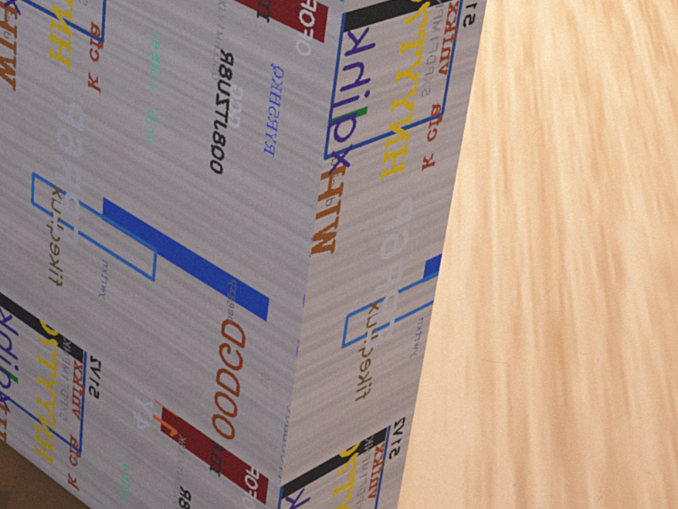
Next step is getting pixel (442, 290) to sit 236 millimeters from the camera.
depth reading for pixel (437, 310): 631 millimeters
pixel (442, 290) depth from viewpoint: 645 millimeters
